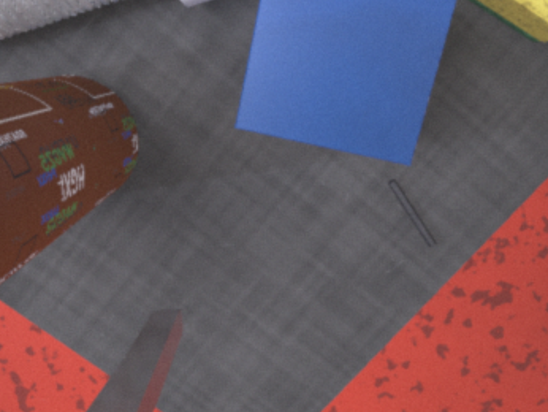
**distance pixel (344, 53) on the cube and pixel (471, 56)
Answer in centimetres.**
Straight line: 7.9 cm.

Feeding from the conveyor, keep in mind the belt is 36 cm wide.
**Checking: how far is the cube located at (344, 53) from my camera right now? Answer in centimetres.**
13.2 cm.

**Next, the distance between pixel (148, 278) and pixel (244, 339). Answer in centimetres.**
5.3 cm or so.

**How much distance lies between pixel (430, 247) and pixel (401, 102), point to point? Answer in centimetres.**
That's roughly 9.4 cm.

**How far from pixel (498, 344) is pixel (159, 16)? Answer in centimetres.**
20.8 cm or so.

